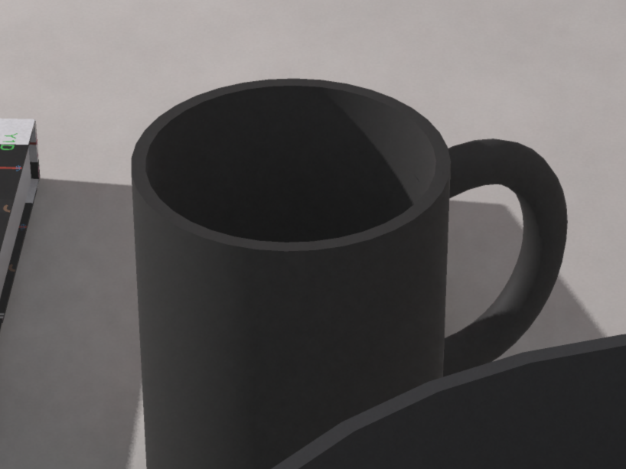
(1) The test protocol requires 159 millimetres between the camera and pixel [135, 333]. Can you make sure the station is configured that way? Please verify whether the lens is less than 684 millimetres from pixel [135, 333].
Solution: Yes.
